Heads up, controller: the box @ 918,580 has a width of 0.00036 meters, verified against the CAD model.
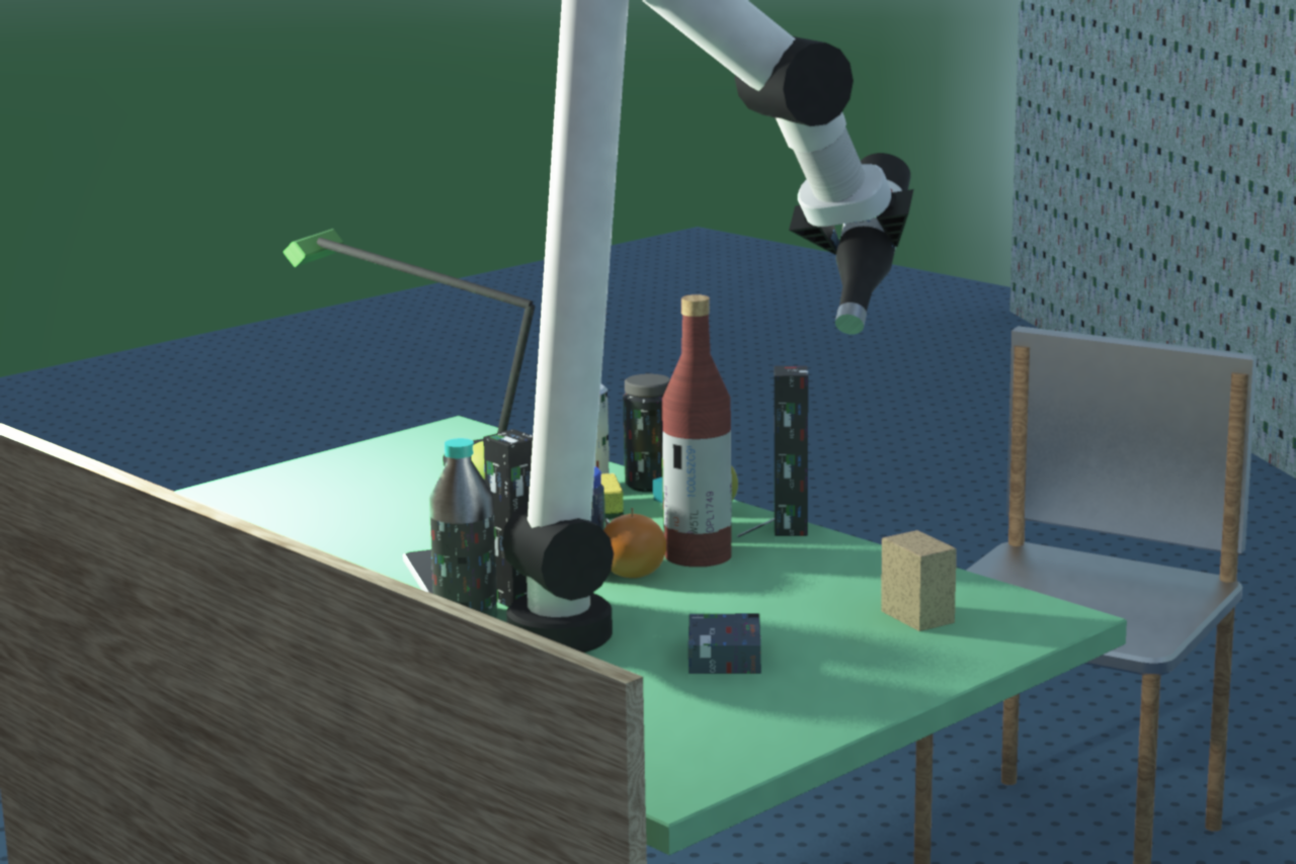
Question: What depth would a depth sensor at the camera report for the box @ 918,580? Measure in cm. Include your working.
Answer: 0.00036 meters can't be right, so I'll go by the picture.
Actual size ≈ 7.8 cm
Edge pixels: (882, 580), (955, 581)
Size in the image = √((955 - 882)² + (581 - 580)²) = 73 px
Focal length ≈ 2320 px
Depth = focal length × actual size / size in the image = 2320 × 7.8 / 73 = 247.9 cm
